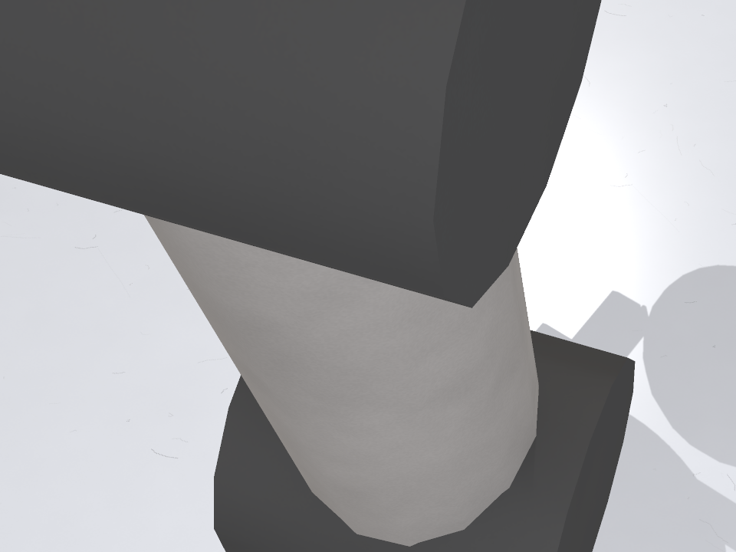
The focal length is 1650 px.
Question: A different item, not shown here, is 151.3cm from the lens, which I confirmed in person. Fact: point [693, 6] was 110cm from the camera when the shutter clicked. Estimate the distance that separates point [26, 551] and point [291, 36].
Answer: 60cm.

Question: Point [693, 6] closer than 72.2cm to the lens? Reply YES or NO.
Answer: NO.

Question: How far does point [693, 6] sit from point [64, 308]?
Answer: 46.9cm.

